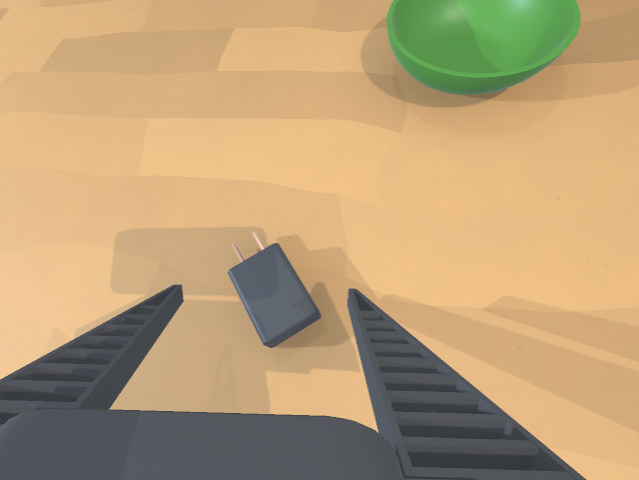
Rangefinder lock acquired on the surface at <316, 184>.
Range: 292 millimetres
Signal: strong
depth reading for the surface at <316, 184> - 292 millimetres.
